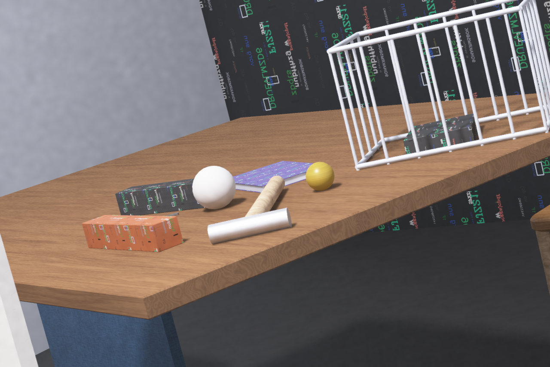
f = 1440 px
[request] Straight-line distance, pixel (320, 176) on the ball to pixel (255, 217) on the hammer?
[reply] Somewhere around 0.22 metres.
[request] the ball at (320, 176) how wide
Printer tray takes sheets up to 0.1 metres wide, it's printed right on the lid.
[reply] I'd estimate 0.04 metres.
